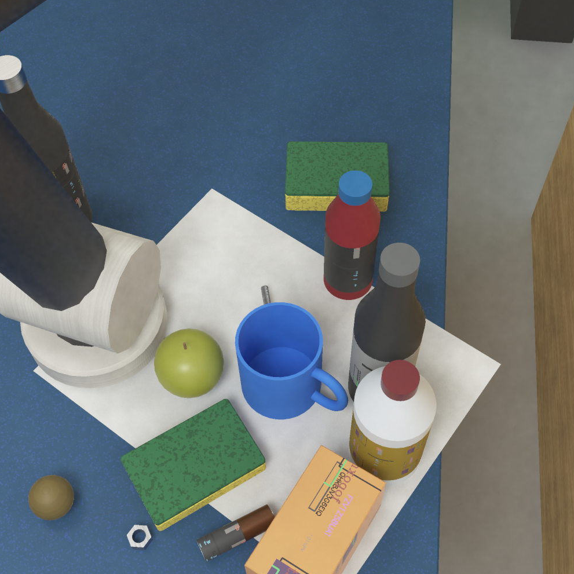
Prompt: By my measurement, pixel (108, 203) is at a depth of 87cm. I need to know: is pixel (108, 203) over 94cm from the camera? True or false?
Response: false

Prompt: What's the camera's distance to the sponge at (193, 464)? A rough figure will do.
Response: approx. 71cm

